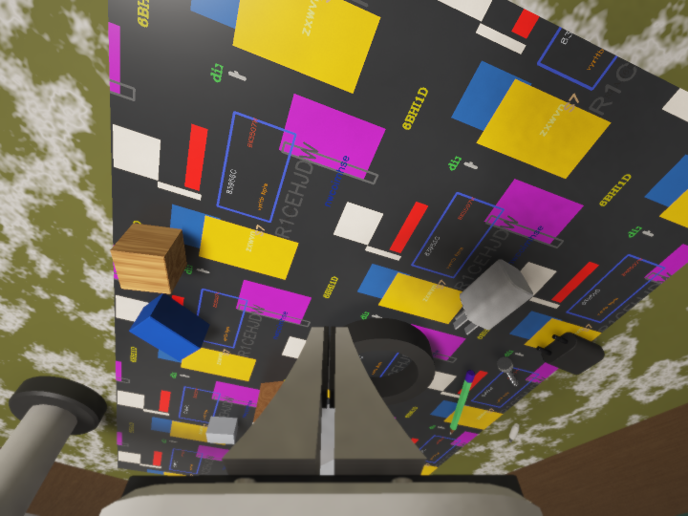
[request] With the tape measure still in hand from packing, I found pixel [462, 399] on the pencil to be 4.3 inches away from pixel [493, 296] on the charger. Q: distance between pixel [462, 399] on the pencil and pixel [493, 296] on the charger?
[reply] 4.3 inches
